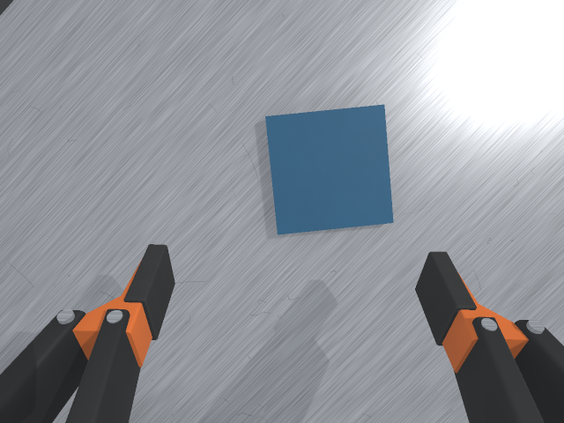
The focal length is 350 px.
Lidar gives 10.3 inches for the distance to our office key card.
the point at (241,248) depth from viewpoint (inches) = 7.6
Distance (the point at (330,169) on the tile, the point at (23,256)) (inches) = 6.7
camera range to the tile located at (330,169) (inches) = 7.2
